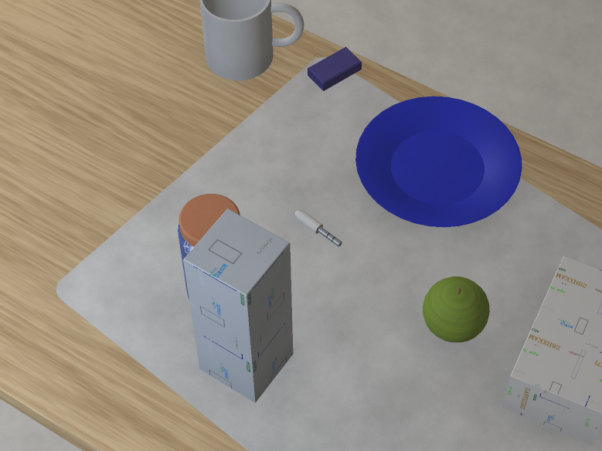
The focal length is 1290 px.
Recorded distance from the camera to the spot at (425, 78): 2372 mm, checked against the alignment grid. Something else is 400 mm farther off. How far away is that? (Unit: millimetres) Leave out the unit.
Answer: 2772
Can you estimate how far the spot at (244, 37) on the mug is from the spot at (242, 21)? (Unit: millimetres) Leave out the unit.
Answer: 25
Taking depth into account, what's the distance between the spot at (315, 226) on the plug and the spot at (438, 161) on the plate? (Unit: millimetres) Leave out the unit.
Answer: 157
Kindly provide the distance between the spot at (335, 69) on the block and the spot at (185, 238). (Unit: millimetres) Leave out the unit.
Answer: 348
